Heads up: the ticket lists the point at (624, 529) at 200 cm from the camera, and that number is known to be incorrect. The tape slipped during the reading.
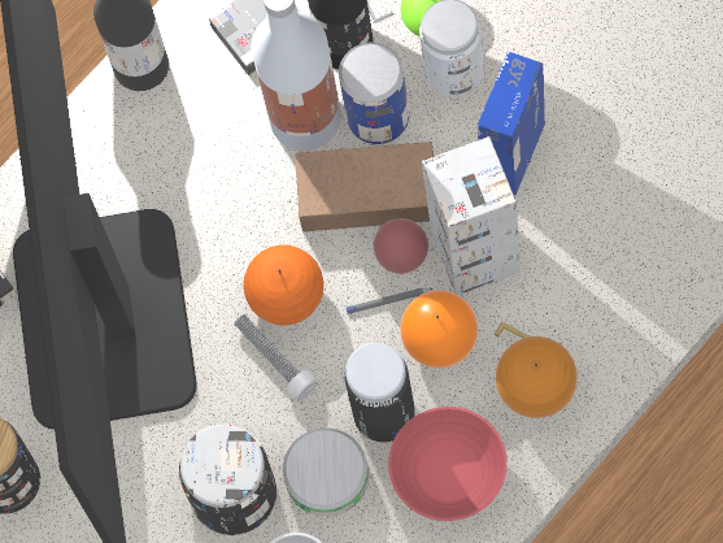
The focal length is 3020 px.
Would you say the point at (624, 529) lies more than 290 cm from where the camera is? Yes
